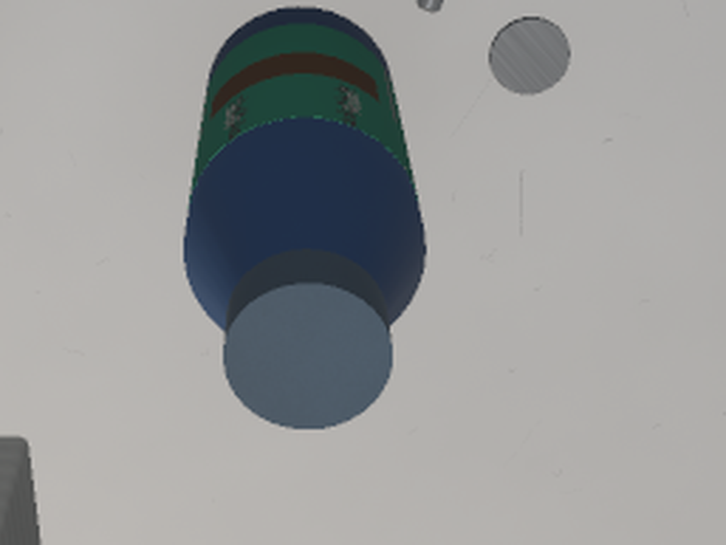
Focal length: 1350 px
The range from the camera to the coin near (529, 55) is 352 millimetres.
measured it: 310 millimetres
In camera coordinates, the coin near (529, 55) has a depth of 310 millimetres.
